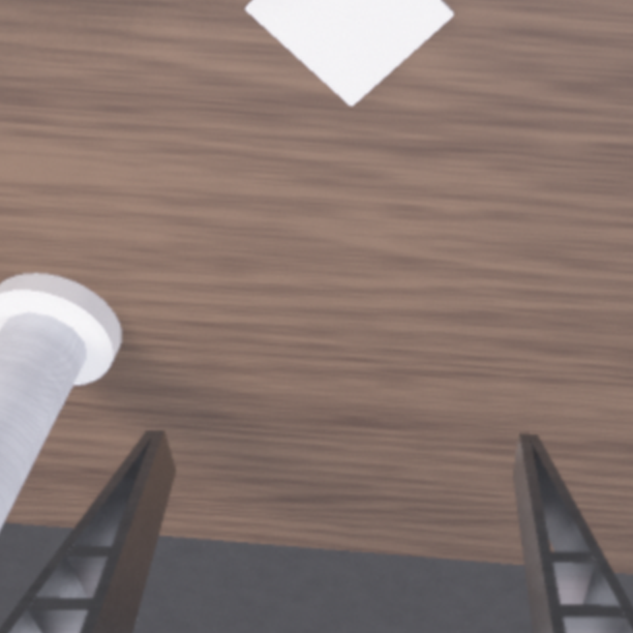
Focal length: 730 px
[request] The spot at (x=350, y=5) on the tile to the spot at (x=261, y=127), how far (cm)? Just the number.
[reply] 8.9
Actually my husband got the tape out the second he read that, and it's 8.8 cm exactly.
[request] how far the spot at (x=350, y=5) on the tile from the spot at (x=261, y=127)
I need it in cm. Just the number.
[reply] 8.8
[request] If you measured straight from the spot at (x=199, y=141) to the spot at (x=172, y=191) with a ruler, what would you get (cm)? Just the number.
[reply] 4.1
